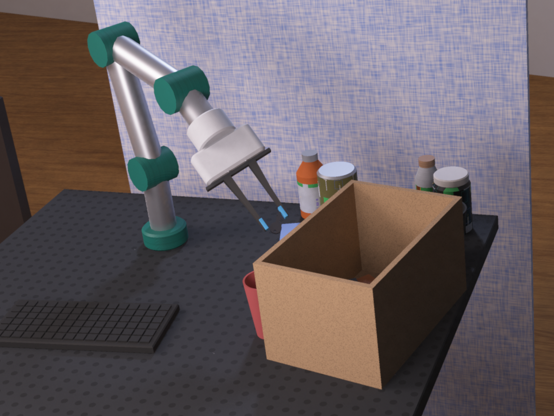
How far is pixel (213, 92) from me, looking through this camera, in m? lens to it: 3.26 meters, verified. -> 3.26 meters
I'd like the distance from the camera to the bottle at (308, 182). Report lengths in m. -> About 2.74 meters
